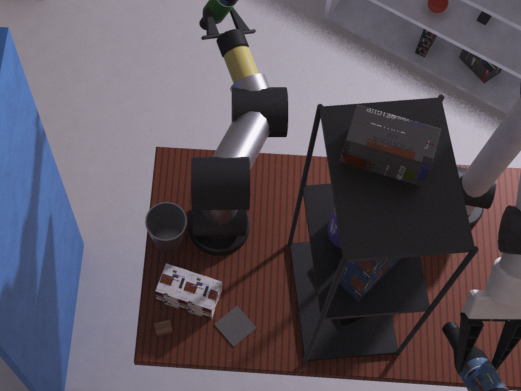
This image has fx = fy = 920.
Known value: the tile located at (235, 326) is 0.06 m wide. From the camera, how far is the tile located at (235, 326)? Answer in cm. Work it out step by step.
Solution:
Actual size ~ 6.0 cm (from the question)
Opposite edges: (224, 335), (246, 316)
Size in the image = sqrt((246 - 224)**2 + (335 - 316)**2) = 29 px
Depth = focal length * actual size / size in the image = 920 * 6.0 / 29 = 190.3 cm
